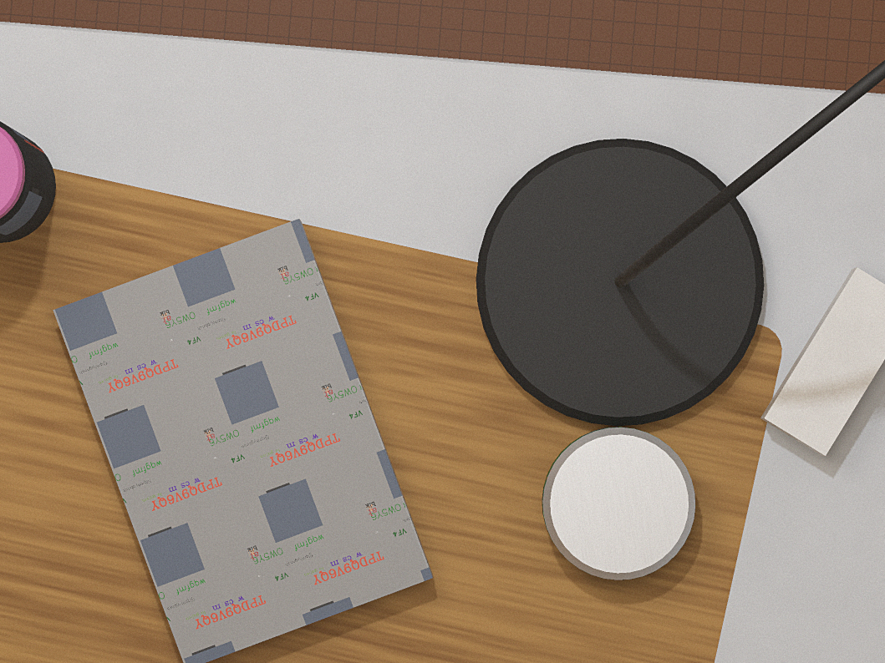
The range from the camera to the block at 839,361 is 2.11 metres.
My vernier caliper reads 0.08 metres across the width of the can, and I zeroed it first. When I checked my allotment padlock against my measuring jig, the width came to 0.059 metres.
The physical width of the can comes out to 0.08 metres.
